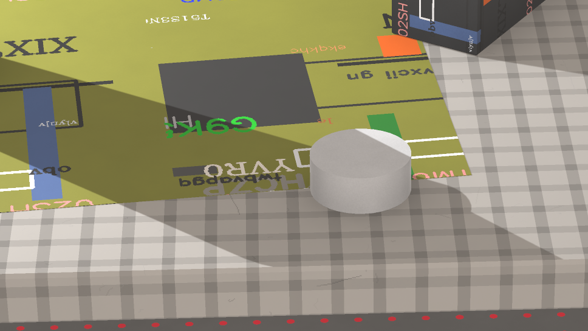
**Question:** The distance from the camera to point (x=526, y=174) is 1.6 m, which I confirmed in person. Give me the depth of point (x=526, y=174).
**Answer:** 1.6 m

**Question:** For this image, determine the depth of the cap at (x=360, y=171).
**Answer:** 1.56 m

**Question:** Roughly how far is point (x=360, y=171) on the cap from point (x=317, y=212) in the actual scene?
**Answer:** 0.04 m

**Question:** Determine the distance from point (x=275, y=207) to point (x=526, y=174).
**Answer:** 0.15 m

